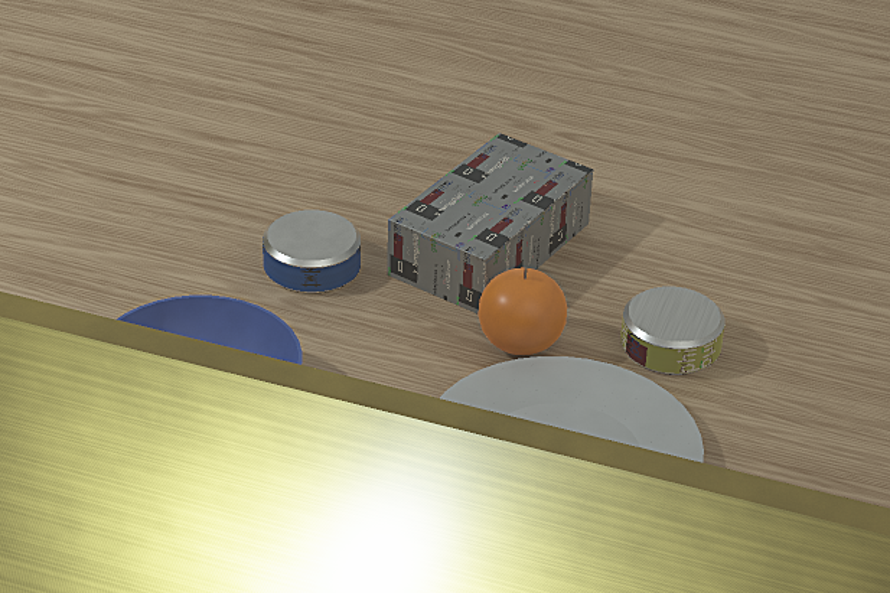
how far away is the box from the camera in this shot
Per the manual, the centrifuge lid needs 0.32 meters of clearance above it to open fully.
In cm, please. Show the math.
Actual size ≈ 18.8 cm
Opposite edges: (409, 285), (569, 160)
Size in the image = √((569 - 409)² + (285 - 160)²) = 203 px
Focal length ≈ 2240 px
Distance = focal length × actual size / size in the image = 2240 × 18.8 / 203 = 207.4 cm
